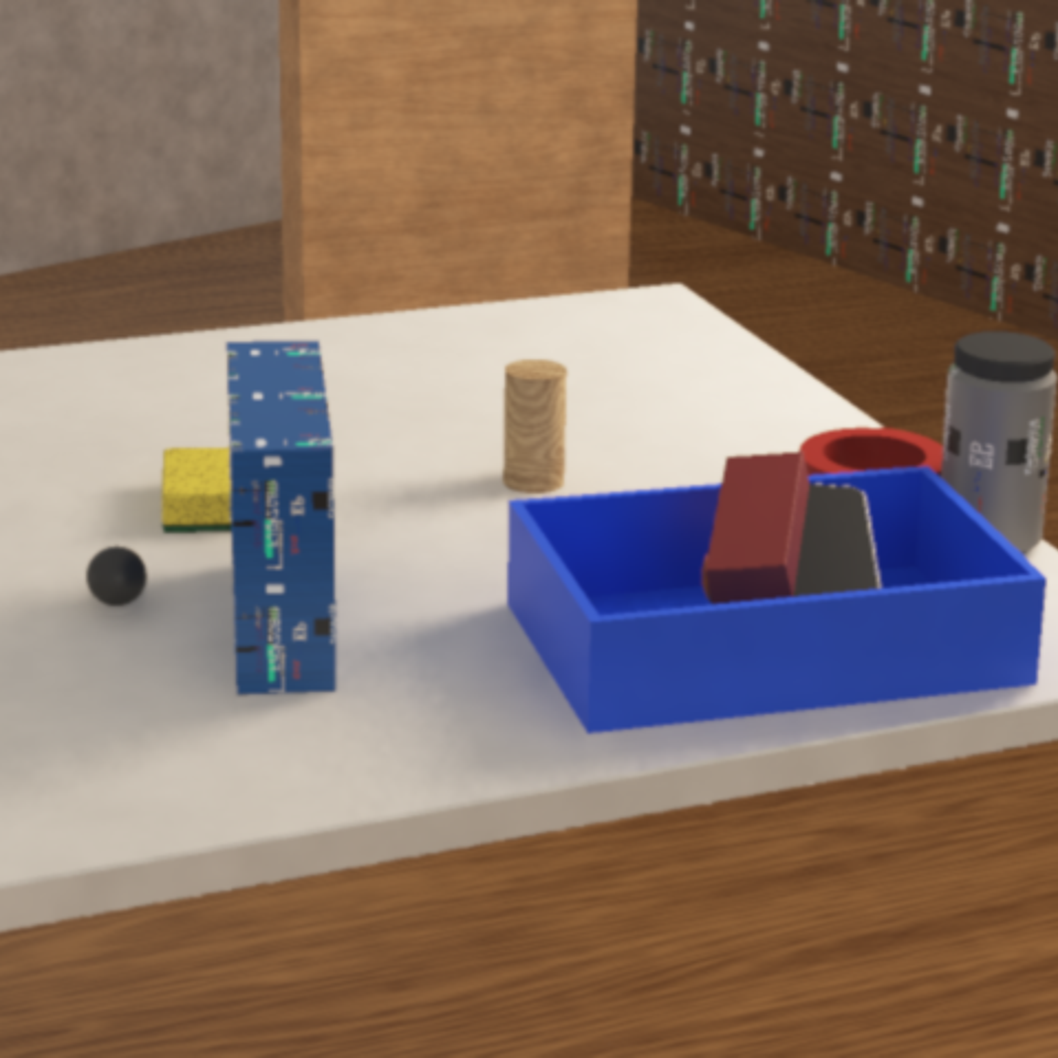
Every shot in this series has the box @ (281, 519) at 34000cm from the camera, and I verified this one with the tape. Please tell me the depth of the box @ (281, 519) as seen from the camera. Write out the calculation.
34000cm can't be right, so I'll go by the picture.
Real span ≈ 6.1 cm
Opposite edges: (233, 518), (334, 515)
Span in the image = √((334 − 233)² + (518 − 515)²) = 101 px
Focal length ≈ 2820 px
Distance = focal length × real span ÷ span in the image = 2820 × 6.1 ÷ 101 = 170.3 cm
